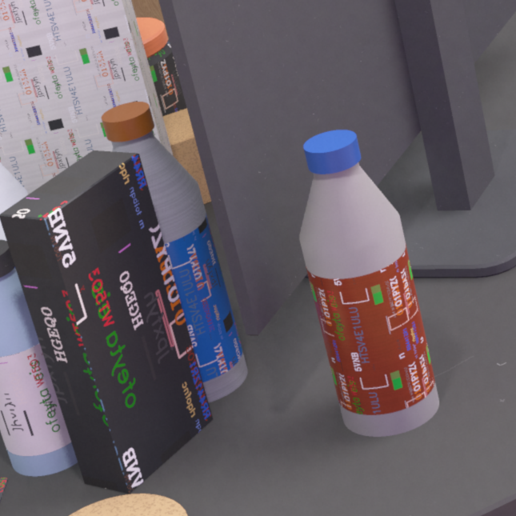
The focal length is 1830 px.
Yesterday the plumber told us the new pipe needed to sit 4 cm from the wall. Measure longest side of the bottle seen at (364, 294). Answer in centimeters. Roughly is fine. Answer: 18 cm
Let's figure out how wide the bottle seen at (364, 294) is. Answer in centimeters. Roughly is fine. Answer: 6 cm
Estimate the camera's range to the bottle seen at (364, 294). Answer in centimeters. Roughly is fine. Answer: 103 cm
